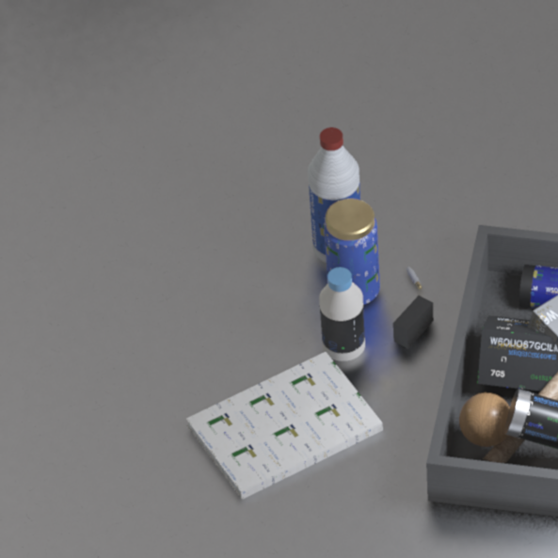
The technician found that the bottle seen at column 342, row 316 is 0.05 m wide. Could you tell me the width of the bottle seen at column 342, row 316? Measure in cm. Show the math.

True size ≈ 5.0 cm (your figure)
No estimate is needed, so the answer is 5.0 cm.
